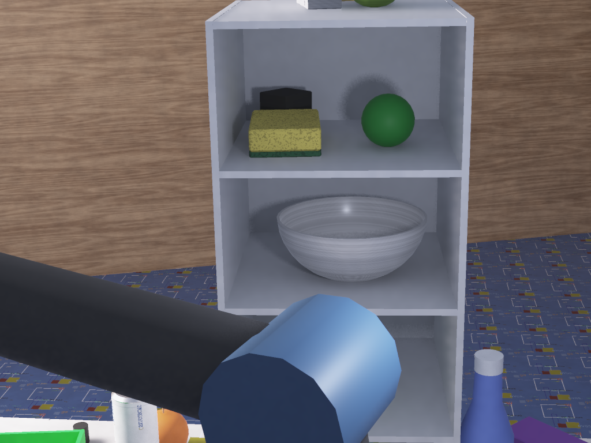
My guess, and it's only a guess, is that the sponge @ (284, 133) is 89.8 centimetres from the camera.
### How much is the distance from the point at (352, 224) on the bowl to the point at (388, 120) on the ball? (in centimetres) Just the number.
18.4

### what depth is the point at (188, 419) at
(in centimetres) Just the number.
305.2

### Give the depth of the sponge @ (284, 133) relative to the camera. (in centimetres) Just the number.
100.6

